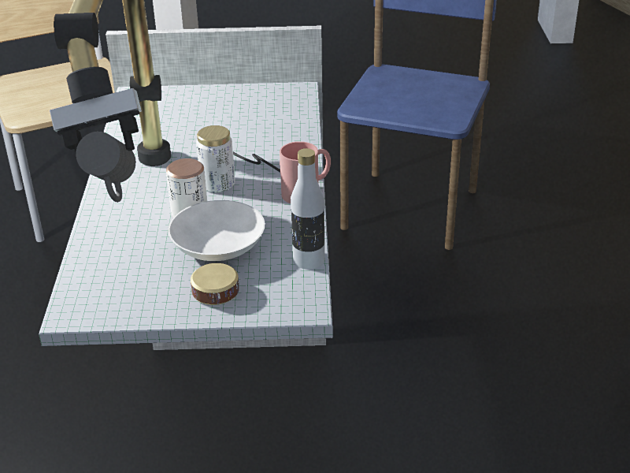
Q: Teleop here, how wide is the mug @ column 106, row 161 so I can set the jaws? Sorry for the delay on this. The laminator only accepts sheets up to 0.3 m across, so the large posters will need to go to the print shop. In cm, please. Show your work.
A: Distance: about 146.6 cm
Opposite edges: (94, 176), (124, 146)
Span in the image = sqrt((124 - 94)^2 + (176 - 146)^2) = 42 px
Focal length: about 970 px
Physical span = distance * span in the image / focal length = 146.6 * 42 / 970 = 6.3 cm
